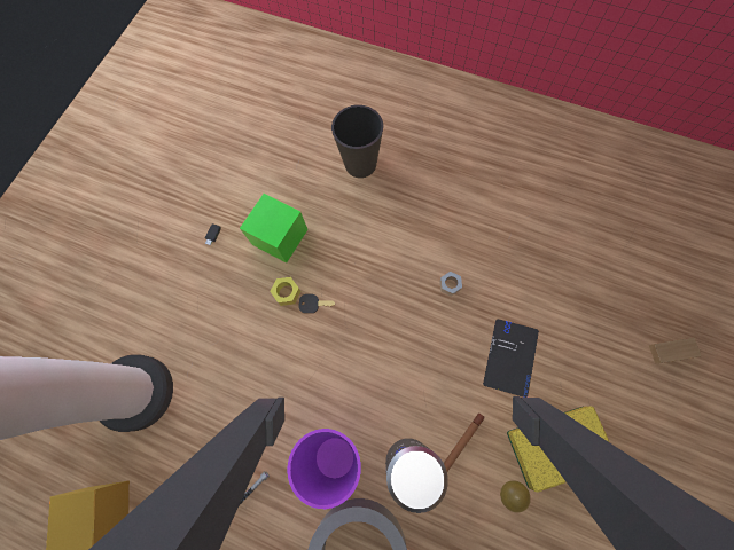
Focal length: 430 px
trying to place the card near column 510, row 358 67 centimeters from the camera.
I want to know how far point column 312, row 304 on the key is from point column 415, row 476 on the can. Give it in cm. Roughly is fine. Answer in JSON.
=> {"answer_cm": 25}
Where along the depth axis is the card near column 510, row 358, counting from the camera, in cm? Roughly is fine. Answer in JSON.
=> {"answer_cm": 53}
